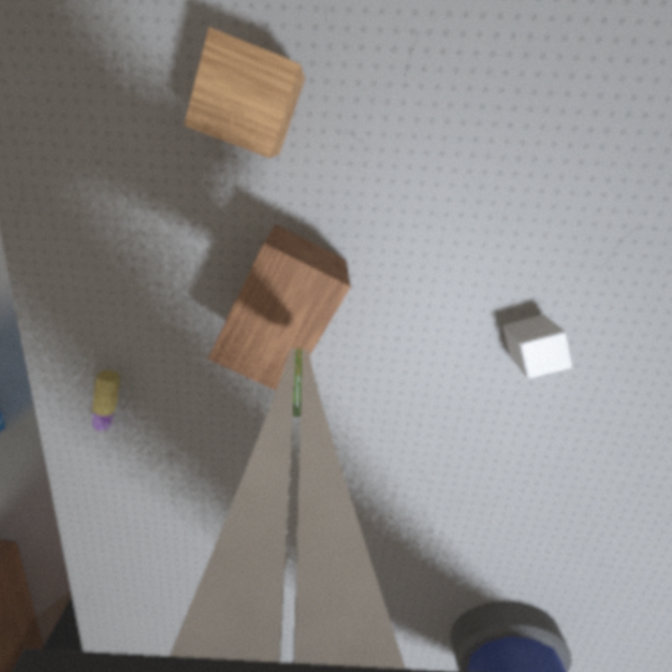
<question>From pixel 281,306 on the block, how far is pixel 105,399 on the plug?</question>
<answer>6.2 inches</answer>
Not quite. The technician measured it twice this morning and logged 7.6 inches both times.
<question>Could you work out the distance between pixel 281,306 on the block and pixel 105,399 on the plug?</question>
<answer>7.6 inches</answer>
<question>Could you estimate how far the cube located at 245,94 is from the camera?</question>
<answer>7.3 inches</answer>
